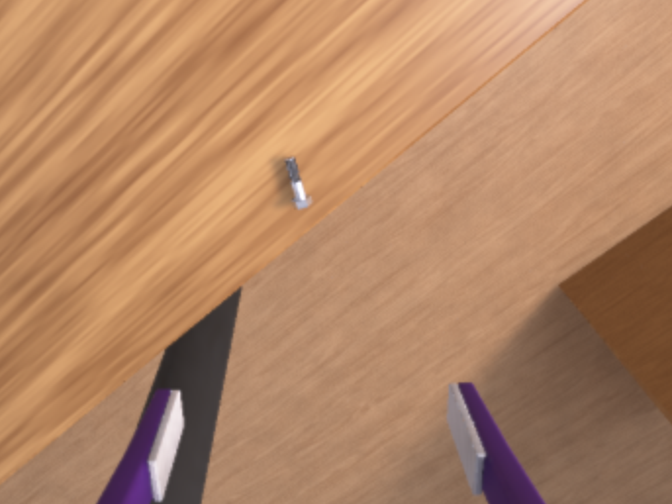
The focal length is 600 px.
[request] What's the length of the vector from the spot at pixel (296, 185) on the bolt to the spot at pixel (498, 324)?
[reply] 113.9 centimetres.
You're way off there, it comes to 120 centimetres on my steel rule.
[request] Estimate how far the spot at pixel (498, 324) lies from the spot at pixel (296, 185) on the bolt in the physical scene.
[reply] 120 centimetres.
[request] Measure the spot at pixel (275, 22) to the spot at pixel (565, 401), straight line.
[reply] 146 centimetres.
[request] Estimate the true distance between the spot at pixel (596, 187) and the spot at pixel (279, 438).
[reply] 95.9 centimetres.
